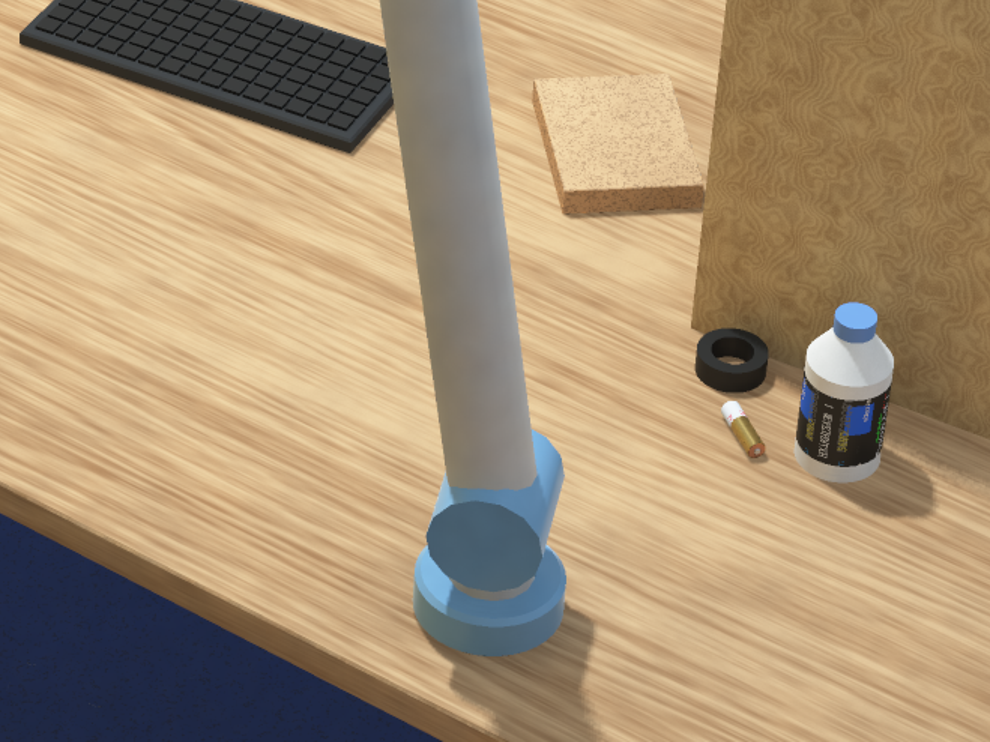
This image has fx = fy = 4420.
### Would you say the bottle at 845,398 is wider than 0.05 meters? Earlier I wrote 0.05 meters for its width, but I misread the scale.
yes

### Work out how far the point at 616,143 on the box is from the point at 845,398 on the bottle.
roughly 0.4 meters

